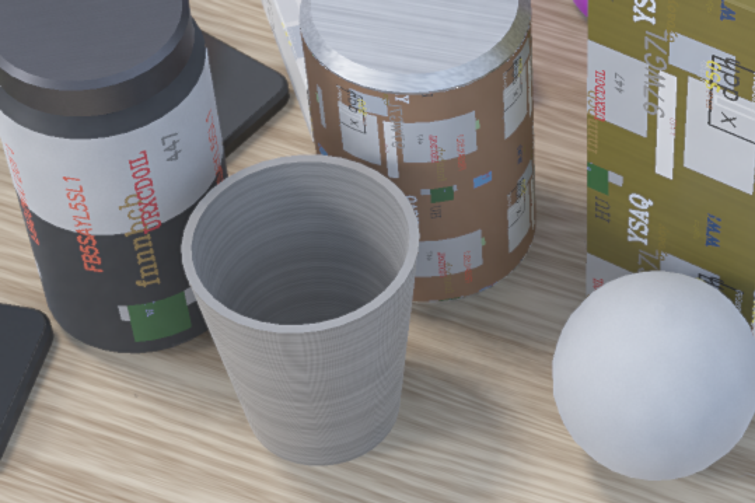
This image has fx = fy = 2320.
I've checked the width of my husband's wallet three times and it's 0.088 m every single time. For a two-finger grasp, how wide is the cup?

The physical width of the cup comes out to 0.066 m.

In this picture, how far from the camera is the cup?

The distance between the lens and the cup is 0.76 m.

